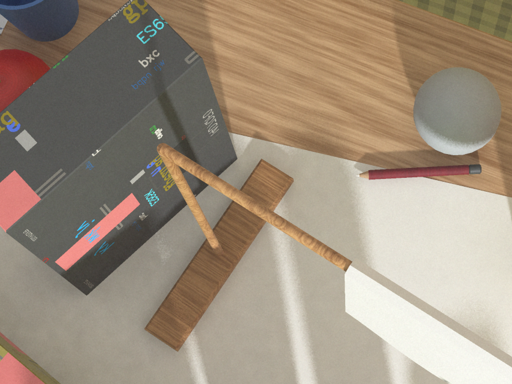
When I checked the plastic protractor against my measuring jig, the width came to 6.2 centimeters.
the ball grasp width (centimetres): 6.5
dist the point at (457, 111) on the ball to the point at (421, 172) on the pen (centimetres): 6.9
